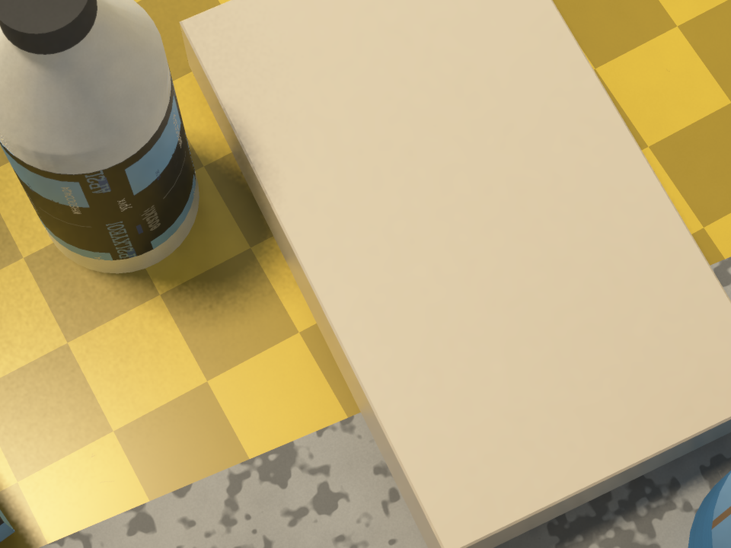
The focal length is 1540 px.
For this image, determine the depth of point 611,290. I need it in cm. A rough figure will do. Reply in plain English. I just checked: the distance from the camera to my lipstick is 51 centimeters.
Point 611,290 sits 55 centimeters from the camera.
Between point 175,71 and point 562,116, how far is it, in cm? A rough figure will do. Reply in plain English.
Measured in 3D, the distance from point 562,116 to point 175,71 is 16 centimeters.
